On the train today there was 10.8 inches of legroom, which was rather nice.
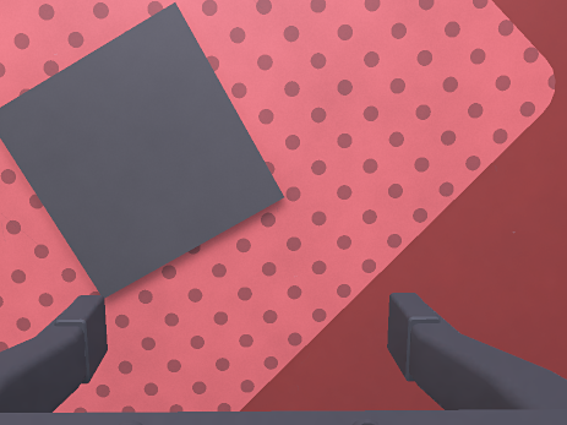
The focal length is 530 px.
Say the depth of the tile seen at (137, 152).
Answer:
~9.8 inches.
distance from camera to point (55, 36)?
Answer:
~9.5 inches.
